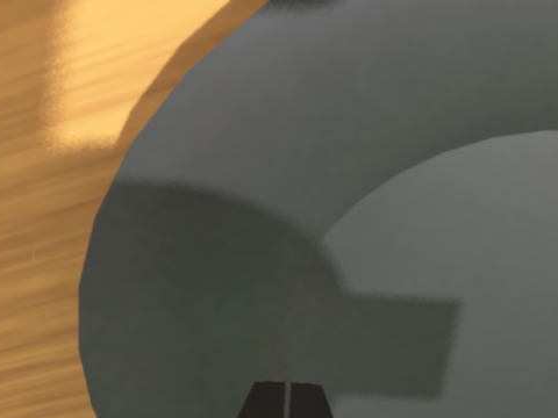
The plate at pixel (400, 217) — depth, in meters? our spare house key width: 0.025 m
0.099 m
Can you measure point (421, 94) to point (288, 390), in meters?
0.066 m
